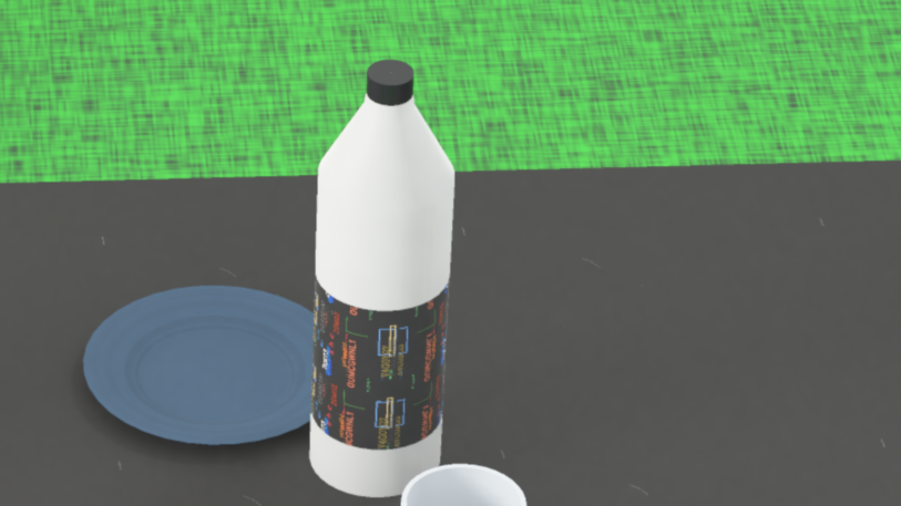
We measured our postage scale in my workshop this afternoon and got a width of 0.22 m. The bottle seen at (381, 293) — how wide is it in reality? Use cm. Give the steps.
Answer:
Depth ≈ 310.9 cm
Edge pixels: (315, 275), (449, 280)
Size in pixels = sqrt((449 - 315)^2 + (280 - 275)^2) = 134 px
Focal length ≈ 4780 px
Physical size = depth * size in pixels / focal length = 310.9 * 134 / 4780 = 8.7 cm
